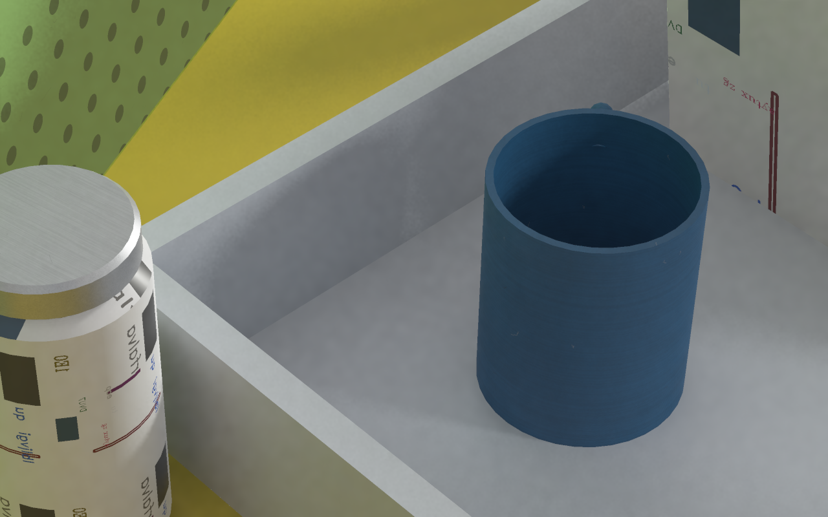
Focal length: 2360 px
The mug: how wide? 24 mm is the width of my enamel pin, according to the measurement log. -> 79 mm
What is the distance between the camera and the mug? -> 836 mm
